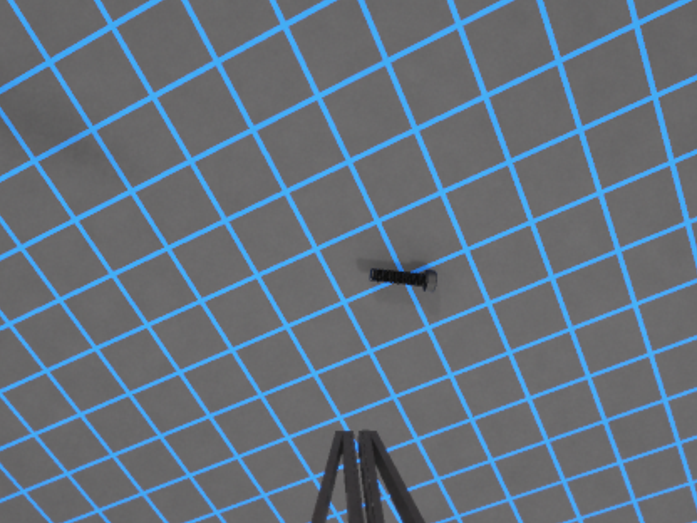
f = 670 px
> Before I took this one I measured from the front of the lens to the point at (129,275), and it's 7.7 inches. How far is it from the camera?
The depth is 7.7 inches.
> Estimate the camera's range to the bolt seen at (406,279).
The depth is 7.7 inches.
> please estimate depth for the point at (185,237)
The camera is 7.5 inches from the point at (185,237).
